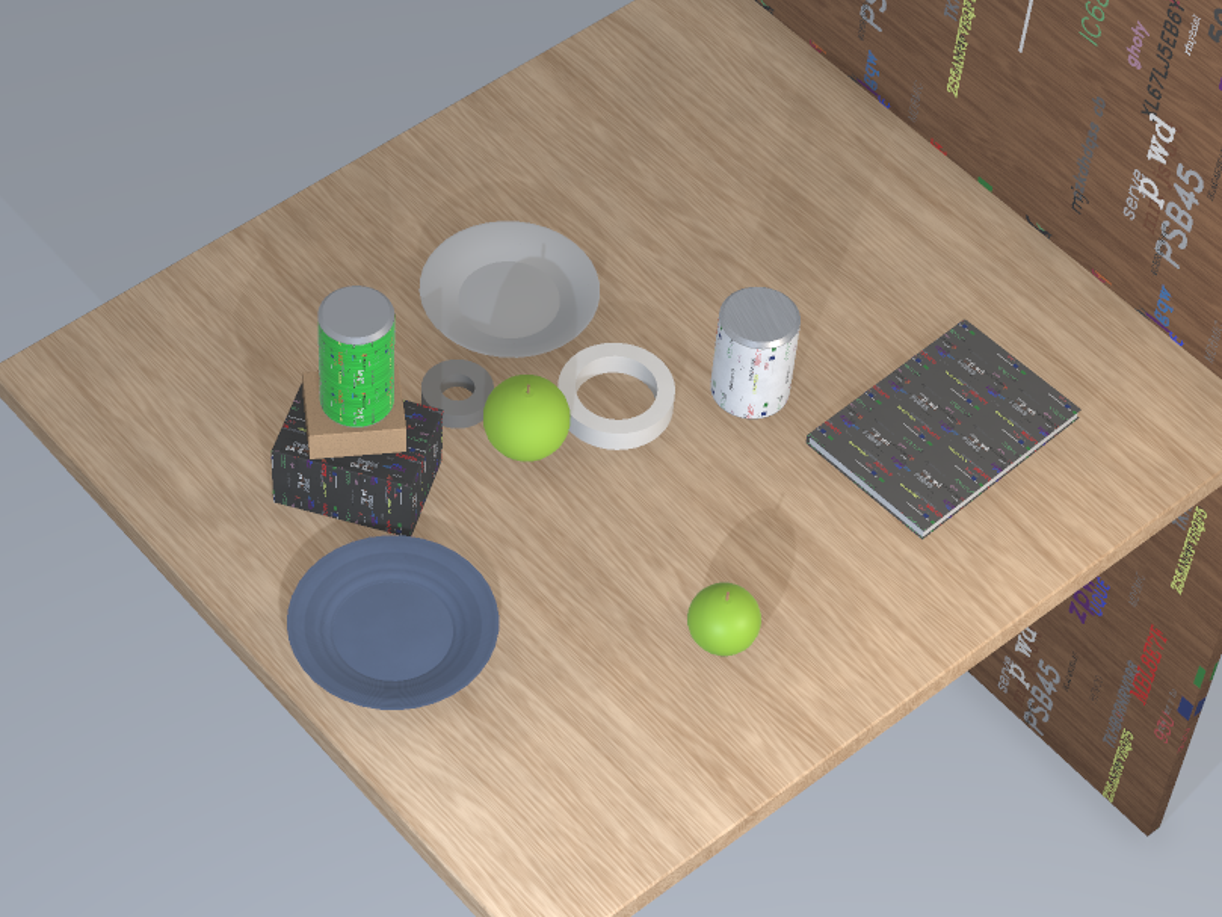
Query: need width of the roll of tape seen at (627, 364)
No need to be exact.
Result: 0.1 m.
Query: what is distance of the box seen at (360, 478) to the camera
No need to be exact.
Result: 2.8 m.
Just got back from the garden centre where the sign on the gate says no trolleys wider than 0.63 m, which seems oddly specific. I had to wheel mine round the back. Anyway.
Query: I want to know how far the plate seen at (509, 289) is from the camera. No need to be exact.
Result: 3 m.
